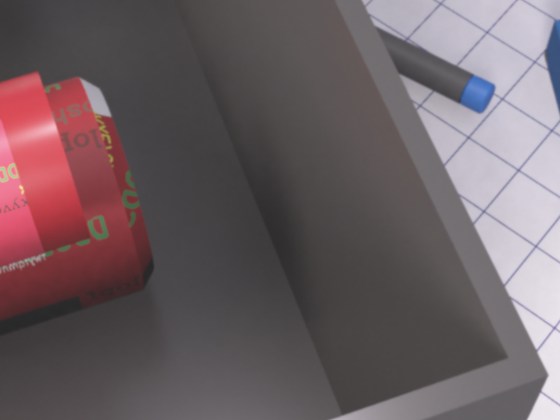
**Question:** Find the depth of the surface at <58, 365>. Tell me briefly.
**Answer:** 52.1 cm or so.

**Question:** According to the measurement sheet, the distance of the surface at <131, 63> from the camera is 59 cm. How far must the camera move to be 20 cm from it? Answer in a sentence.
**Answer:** It works out to 39 cm.

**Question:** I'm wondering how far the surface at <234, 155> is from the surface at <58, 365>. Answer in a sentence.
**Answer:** It comes to 11.8 cm.

